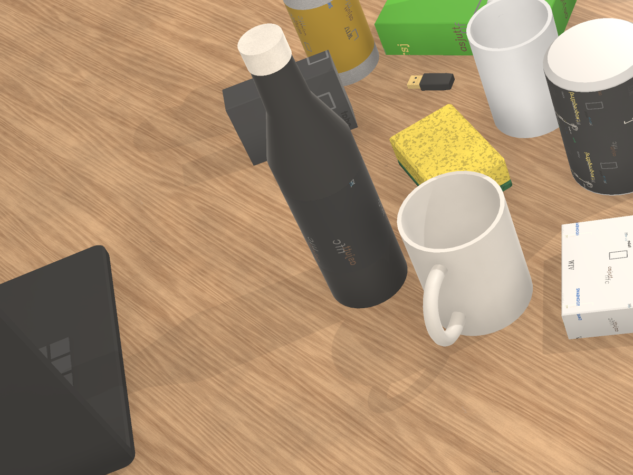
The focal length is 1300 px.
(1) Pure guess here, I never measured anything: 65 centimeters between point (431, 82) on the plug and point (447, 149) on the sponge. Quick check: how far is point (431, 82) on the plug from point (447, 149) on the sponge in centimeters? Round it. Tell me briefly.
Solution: My estimate is 11 centimeters.
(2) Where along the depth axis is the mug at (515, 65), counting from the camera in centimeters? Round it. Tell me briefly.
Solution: Depth: 96 centimeters.
